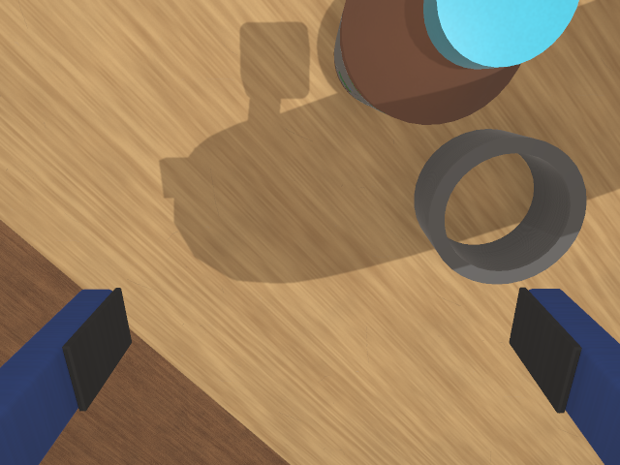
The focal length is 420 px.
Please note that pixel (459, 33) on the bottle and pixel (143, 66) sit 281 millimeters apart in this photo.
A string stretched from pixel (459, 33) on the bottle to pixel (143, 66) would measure 281 millimeters.
